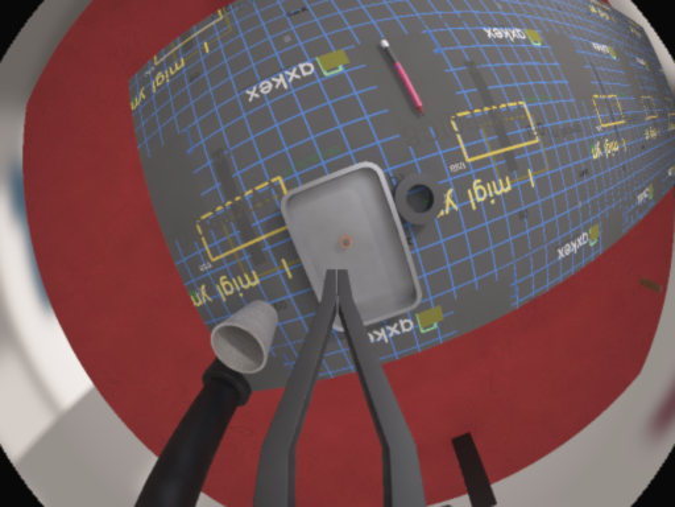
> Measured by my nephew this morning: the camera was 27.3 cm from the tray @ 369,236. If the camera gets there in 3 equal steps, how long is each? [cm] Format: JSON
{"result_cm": 9.1}
